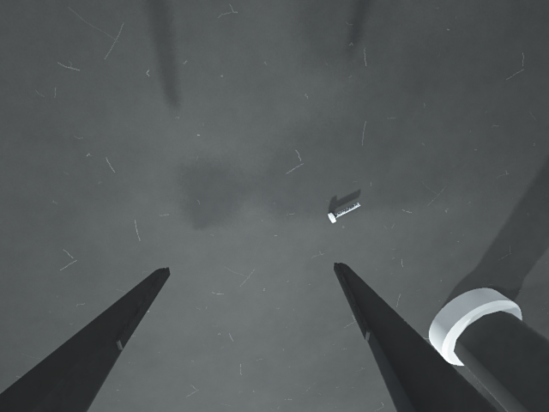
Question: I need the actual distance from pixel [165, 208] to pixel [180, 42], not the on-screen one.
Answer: about 3.8 inches

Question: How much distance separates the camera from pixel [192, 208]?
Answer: about 6 inches

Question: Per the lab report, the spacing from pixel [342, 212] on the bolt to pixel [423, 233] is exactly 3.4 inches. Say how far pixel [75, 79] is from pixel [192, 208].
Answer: about 3.6 inches

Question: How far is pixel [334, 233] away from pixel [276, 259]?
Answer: about 2 inches

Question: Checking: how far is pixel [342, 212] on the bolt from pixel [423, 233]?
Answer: 3.4 inches

